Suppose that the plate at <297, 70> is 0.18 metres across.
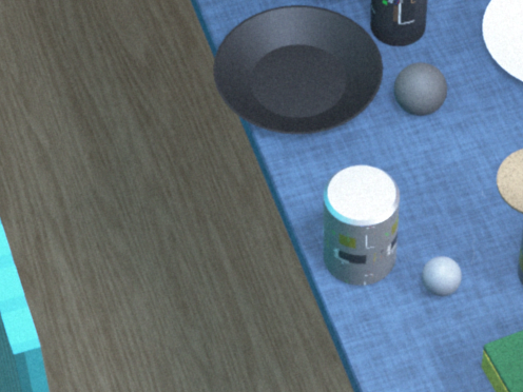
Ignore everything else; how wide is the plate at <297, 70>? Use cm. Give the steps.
True size = 18.0 cm, as given
Answer: 18.0 cm
